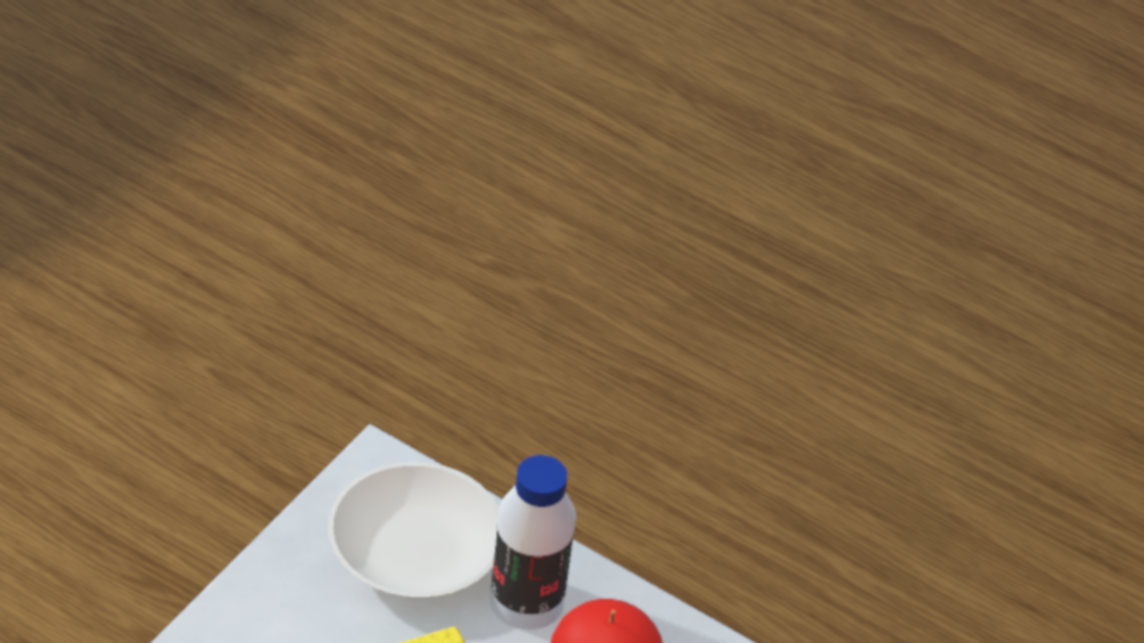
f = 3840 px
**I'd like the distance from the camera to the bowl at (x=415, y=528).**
Roughly 2.41 meters.

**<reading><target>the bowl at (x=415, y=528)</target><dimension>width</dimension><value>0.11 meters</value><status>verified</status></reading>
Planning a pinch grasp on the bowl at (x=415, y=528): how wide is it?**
0.11 meters.

